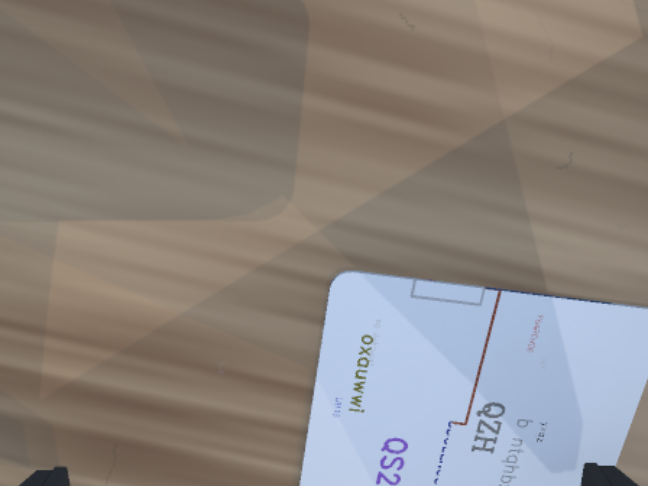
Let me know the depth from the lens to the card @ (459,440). 109 millimetres
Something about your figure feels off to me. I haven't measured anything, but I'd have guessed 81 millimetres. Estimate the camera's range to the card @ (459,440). 109 millimetres
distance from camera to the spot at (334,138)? 92 millimetres
